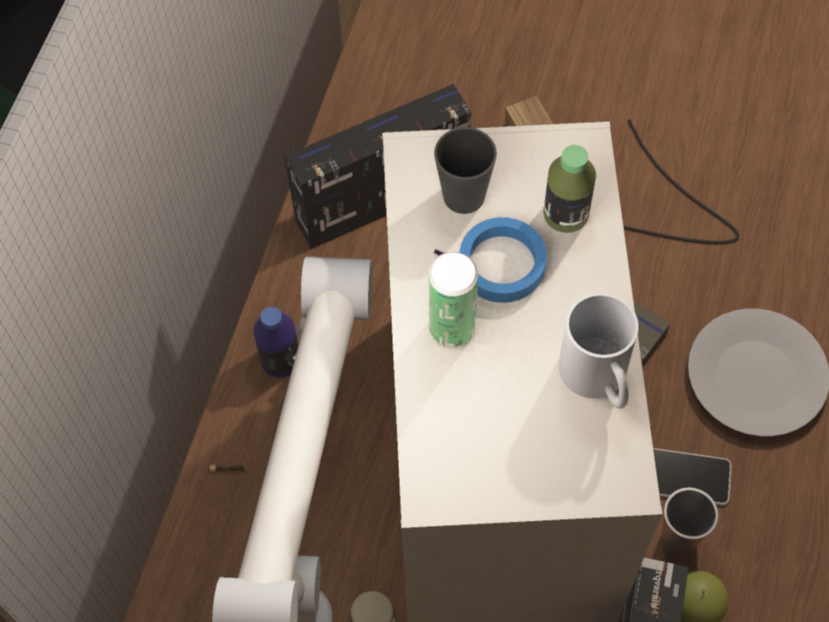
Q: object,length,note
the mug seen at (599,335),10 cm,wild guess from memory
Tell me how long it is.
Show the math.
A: Depth ≈ 158.7 cm
Endpoints: (591, 397), (605, 293)
Span in the image = √((605 - 591)² + (397 - 293)²) = 105 px
Focal length ≈ 1450 px
Real span = depth · span in the image / focal length = 158.7 · 105 / 1450 = 11.5 cm
